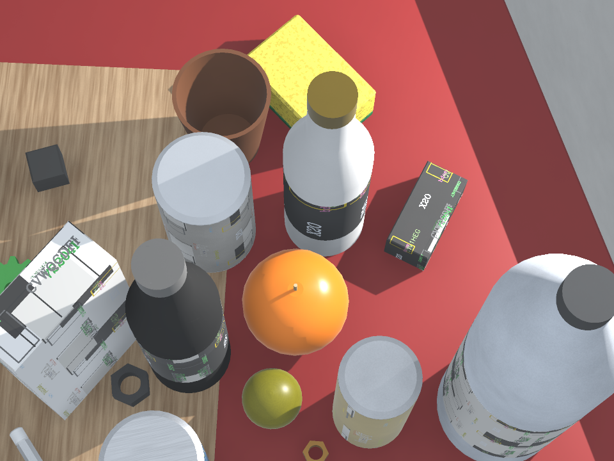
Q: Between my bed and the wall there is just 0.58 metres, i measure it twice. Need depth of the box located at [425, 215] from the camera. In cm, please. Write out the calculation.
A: Actual span ≈ 7.4 cm
Endpoints: (402, 260), (448, 170)
Apparent span = √((448 - 402)² + (260 - 170)²) = 101 px
Focal length ≈ 1280 px
Distance from the camera = focal length · actual span / apparent span = 1280 · 7.4 / 101 = 93.8 cm
